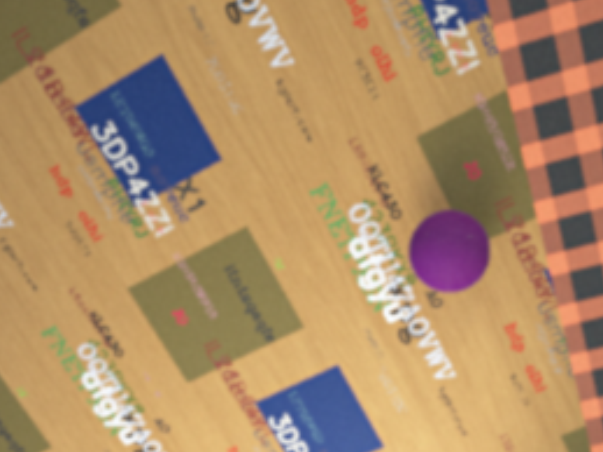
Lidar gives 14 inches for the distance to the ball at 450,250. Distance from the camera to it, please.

14 inches

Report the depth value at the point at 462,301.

16.1 inches

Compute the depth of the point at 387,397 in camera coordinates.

17.1 inches

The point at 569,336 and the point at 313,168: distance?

8.1 inches

